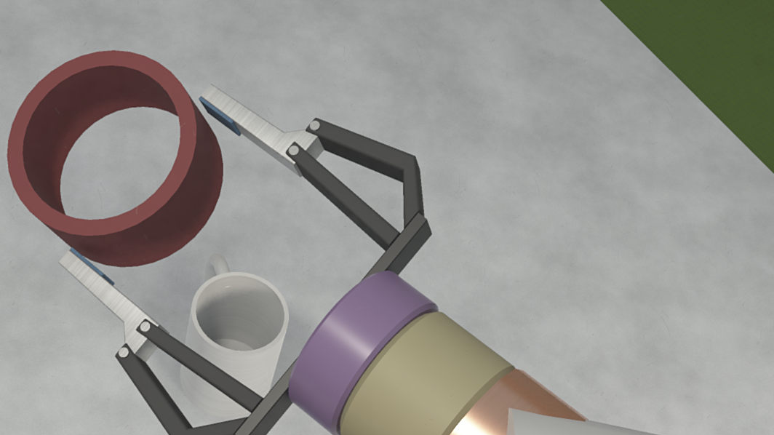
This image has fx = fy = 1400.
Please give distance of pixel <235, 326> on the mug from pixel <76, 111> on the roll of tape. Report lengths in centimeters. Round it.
35
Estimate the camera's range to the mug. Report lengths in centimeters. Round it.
101
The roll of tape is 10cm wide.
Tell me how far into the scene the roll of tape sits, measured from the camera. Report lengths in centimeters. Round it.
67
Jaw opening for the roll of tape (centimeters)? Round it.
10
